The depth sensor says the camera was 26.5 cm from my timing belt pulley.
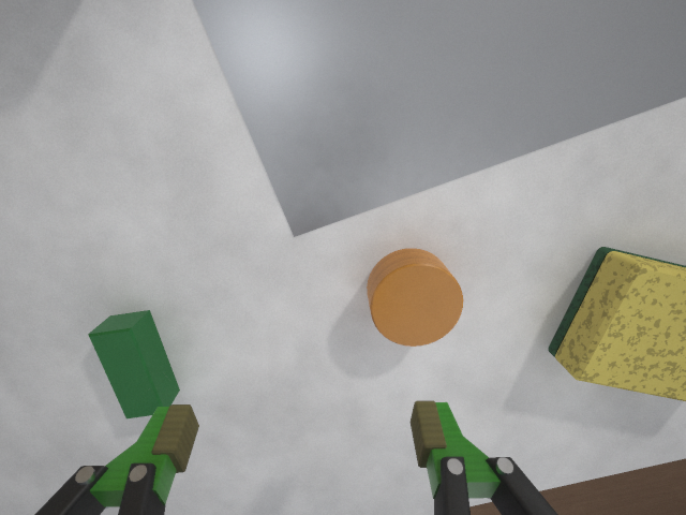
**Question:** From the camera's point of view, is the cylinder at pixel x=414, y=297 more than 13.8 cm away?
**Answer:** yes

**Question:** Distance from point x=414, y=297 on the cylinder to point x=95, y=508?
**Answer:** 13.3 cm

